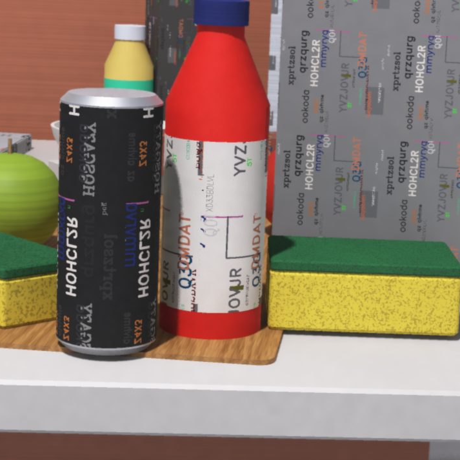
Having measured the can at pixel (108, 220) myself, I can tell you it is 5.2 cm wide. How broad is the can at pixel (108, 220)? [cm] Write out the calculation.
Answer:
True size: about 5.2 cm (given)
Answer: 5.2 cm
